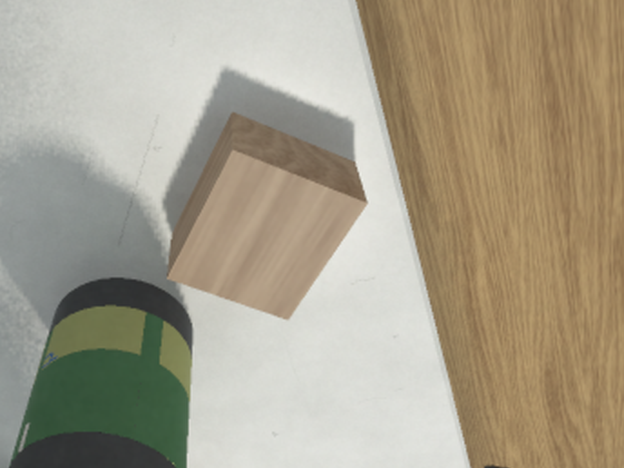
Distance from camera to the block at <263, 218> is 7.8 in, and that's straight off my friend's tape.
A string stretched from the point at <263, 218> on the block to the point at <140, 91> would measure 2 in.
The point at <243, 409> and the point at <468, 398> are 58.5 in apart.
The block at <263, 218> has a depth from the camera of 7.8 in.
